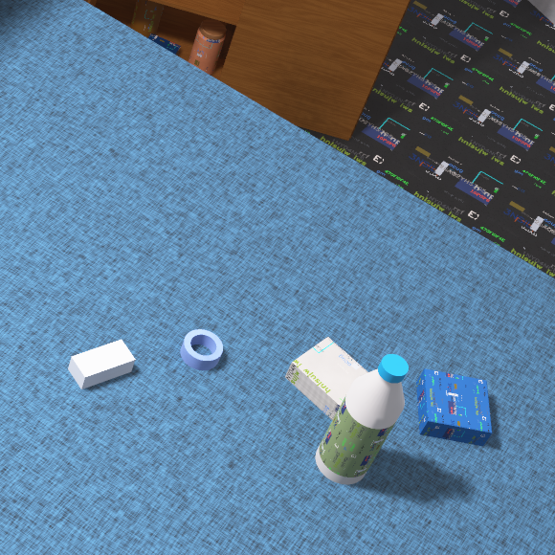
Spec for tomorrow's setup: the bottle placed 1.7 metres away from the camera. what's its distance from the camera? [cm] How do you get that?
Actual size ≈ 6.0 cm
Endpoints: (341, 404), (389, 432)
Size in the image = √((389 - 341)² + (432 - 404)²) = 56 px
Focal length ≈ 1490 px
Distance = focal length · actual size / size in the image = 1490 · 6.0 / 56 = 159.6 cm
